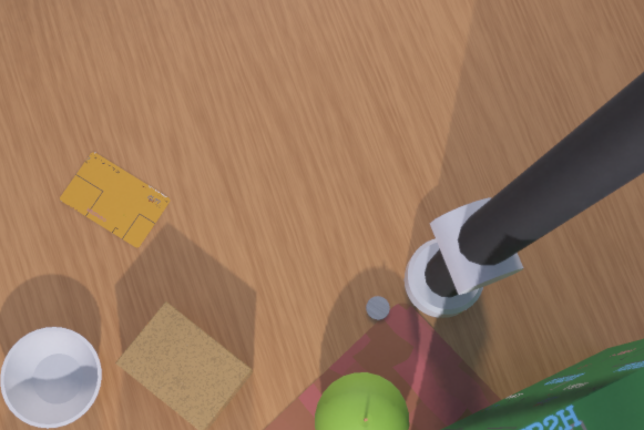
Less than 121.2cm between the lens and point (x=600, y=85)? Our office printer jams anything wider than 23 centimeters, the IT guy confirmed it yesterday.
Yes

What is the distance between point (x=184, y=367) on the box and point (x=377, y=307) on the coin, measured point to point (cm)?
18cm

